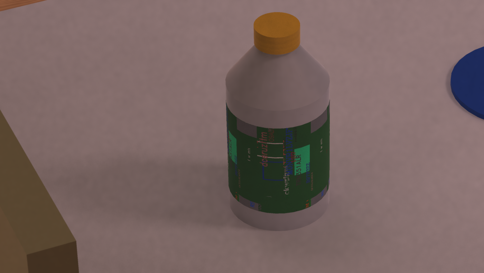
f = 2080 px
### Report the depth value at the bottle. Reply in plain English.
The distance between the lens and the bottle is 1.34 metres.

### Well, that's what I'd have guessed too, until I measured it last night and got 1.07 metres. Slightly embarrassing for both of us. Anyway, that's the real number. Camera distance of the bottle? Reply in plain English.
The scene depth at the bottle is 1.07 metres.

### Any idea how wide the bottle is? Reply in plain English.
The bottle measures 0.05 metres across.

